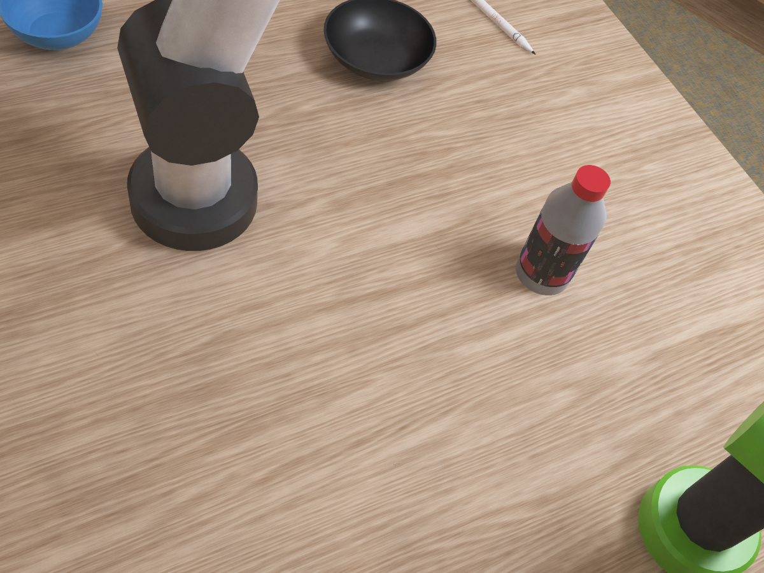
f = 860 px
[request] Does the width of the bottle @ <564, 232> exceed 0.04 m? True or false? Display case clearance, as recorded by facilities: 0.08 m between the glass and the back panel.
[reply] True
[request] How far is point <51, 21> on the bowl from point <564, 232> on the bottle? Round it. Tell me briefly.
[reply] Close to 0.6 m.
